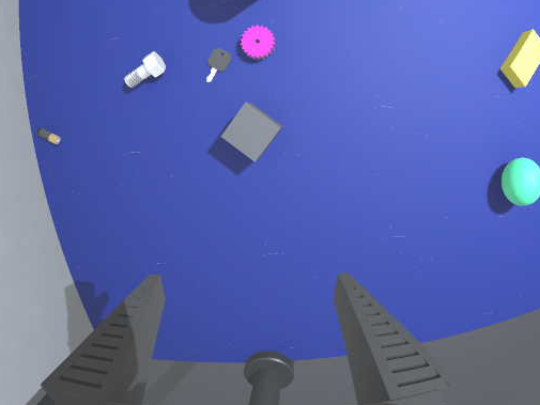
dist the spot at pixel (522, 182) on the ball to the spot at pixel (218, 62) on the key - 44 cm.
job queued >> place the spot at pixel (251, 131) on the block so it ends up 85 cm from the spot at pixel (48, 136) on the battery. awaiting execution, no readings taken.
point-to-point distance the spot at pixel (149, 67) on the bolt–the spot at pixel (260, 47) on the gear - 15 cm.
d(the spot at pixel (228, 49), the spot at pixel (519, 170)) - 43 cm.
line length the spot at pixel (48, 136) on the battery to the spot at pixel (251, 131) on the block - 36 cm.
